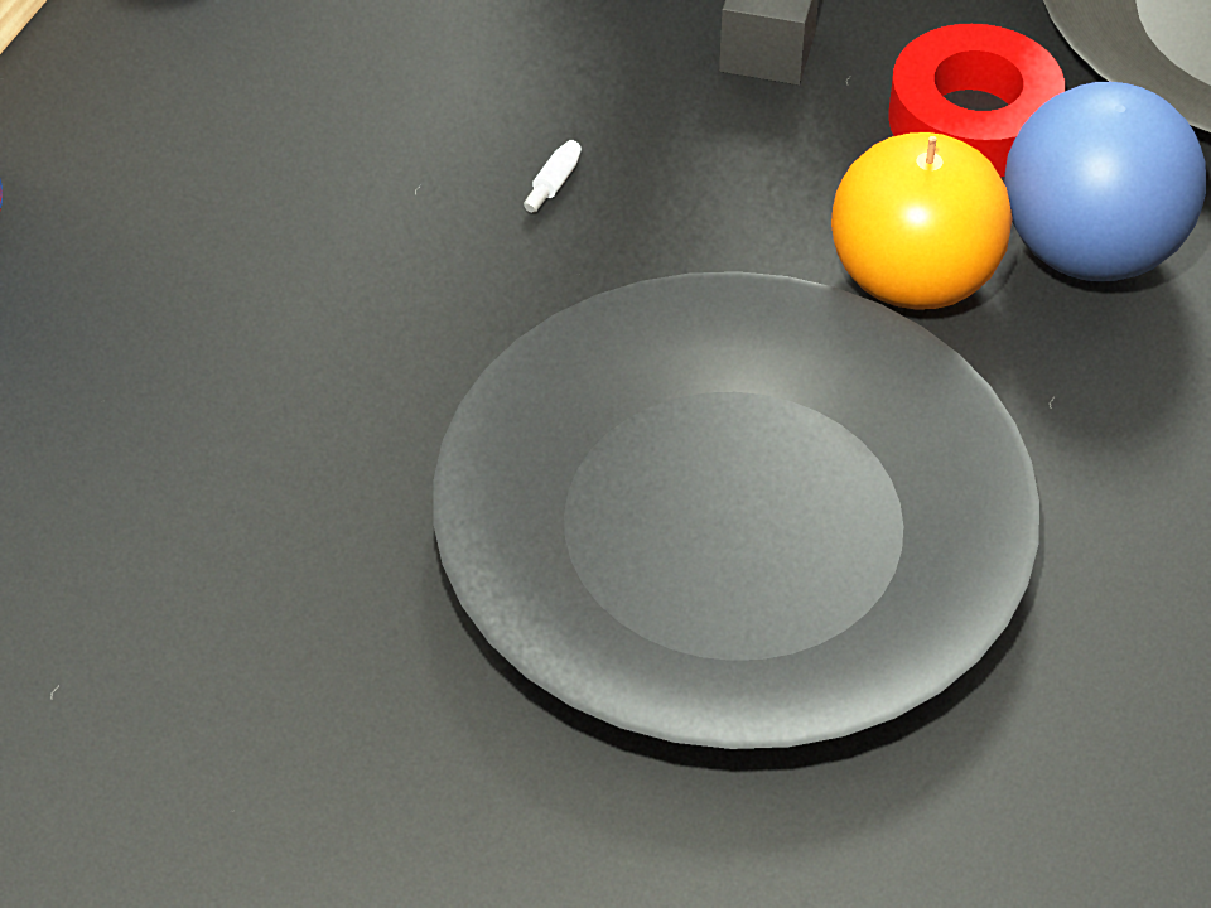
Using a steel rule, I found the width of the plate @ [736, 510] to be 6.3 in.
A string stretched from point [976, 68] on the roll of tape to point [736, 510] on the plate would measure 7.4 in.
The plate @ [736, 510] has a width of 6.3 in.
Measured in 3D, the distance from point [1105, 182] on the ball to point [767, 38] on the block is 5.2 in.
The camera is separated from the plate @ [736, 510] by 26.6 in.
